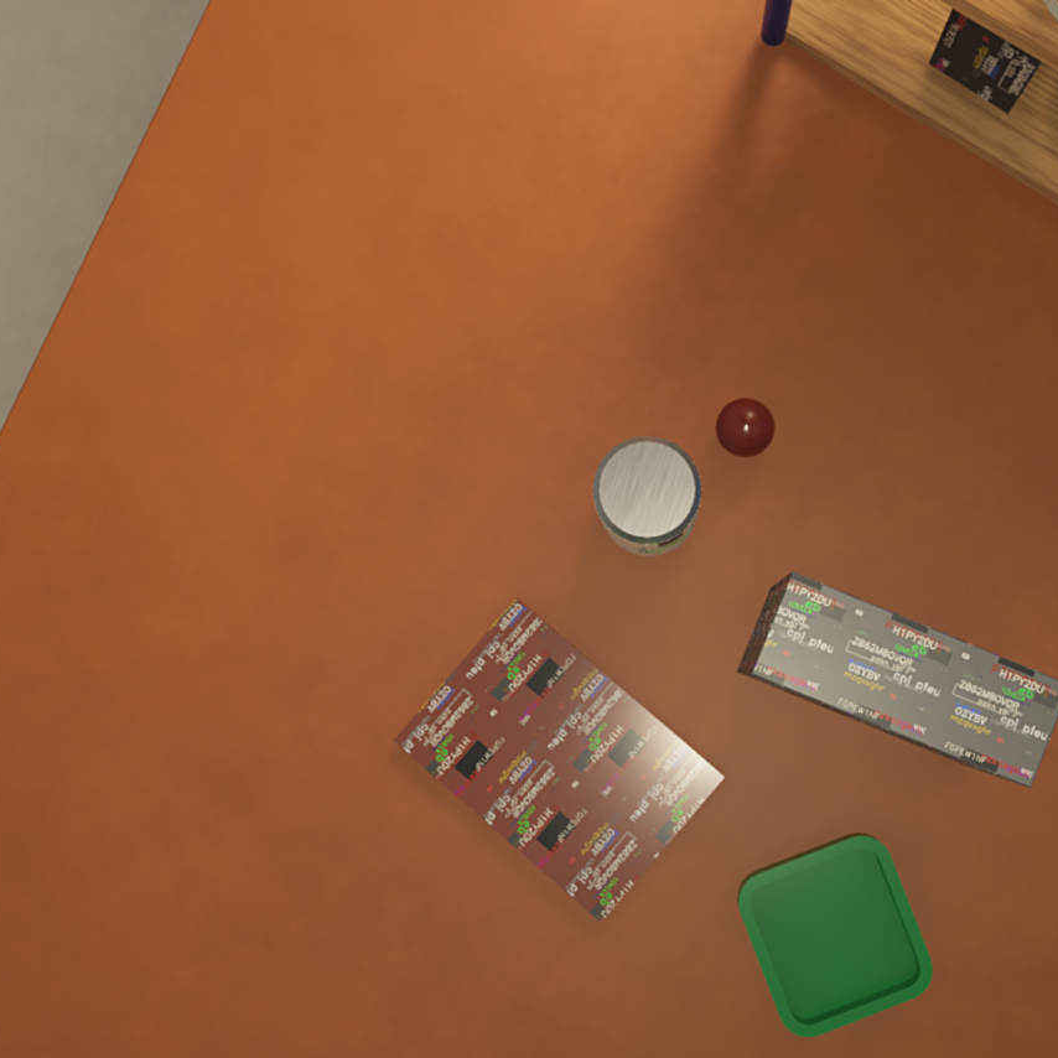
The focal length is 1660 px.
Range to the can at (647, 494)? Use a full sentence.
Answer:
The camera sees the can at (647, 494) at a depth of 39.6 inches.
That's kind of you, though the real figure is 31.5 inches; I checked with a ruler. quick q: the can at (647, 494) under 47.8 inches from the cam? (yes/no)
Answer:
Yes.
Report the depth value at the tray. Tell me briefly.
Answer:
The tray is at a depth of 34.5 inches.
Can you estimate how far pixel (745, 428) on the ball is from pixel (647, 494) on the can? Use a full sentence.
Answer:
The 3D distance between pixel (647, 494) on the can and pixel (745, 428) on the ball comes to 3.6 inches.
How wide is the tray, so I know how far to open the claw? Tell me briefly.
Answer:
The width across the tray works out to 3.3 inches.
